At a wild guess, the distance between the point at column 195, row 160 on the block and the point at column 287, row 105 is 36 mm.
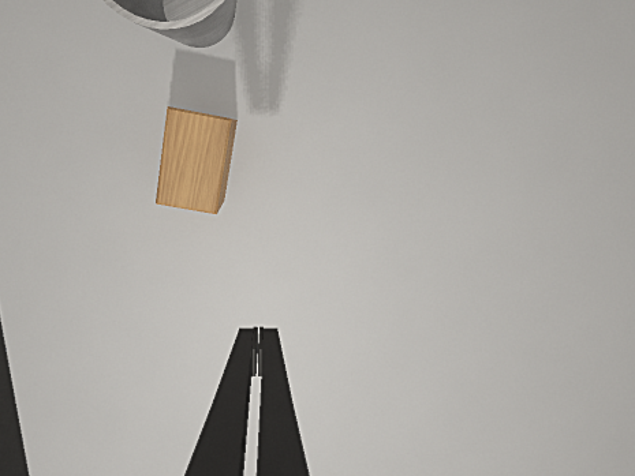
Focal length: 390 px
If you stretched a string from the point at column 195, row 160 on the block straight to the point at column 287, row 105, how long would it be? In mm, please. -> 82
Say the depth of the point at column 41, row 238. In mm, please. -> 261
